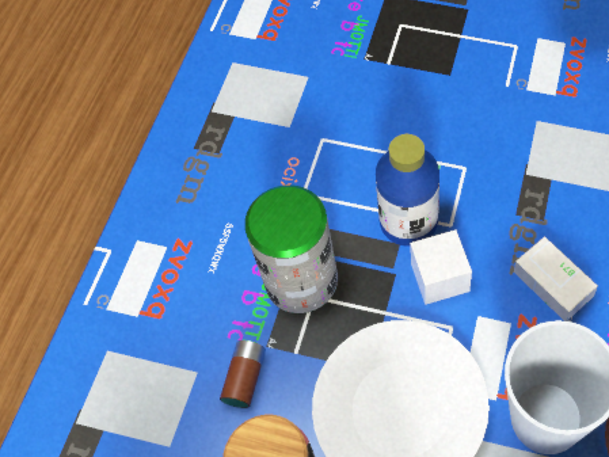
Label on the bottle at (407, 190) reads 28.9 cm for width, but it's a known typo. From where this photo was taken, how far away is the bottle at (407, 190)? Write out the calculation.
Real size ≈ 5.2 cm
Edge pixels: (377, 190), (438, 190)
Size in the image = 438 − 377 = 61 px
Focal length ≈ 930 px
Distance = focal length × real size / size in the image = 930 × 5.2 / 61 = 79.3 cm
